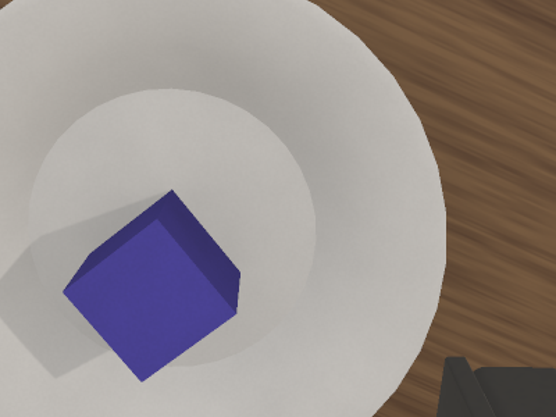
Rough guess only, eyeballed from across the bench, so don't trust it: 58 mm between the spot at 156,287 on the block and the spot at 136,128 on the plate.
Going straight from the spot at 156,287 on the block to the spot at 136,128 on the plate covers 45 mm.
